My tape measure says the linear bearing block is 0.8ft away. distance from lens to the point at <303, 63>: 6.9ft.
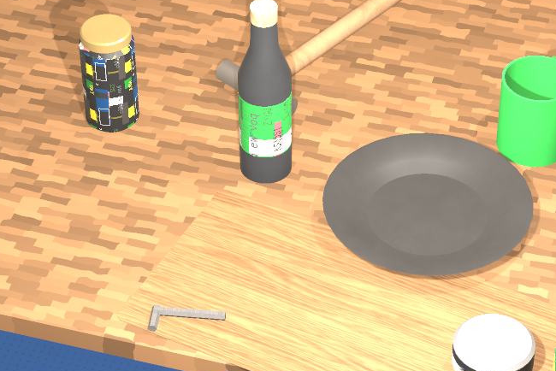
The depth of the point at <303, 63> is 6.9ft.
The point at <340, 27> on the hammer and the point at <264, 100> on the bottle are 0.8ft apart.
